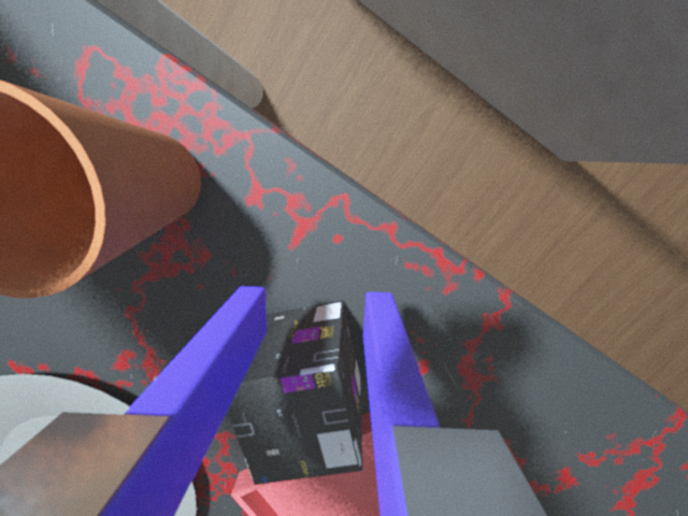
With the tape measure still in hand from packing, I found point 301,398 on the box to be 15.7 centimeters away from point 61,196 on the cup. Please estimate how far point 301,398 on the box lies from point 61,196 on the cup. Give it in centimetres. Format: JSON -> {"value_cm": 15.7}
